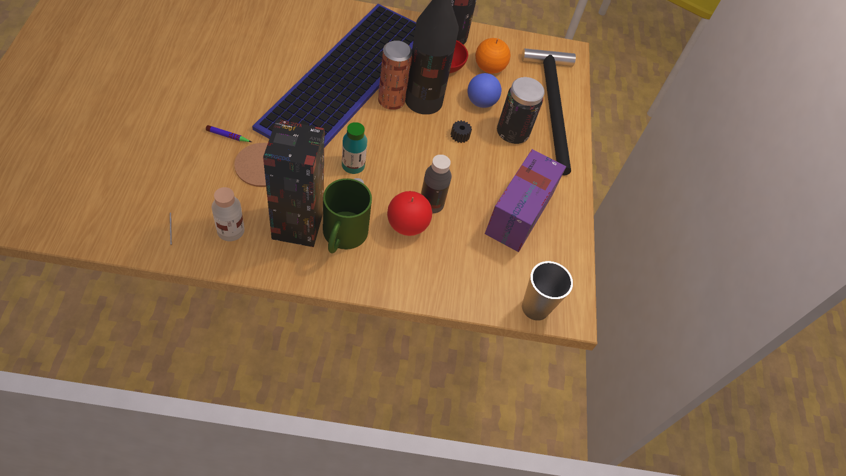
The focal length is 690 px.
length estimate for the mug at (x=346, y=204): 0.117m
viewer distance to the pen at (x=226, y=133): 1.251m
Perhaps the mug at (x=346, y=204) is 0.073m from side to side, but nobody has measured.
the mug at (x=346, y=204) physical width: 0.074m
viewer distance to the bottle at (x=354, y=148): 1.194m
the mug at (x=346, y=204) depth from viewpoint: 1.182m
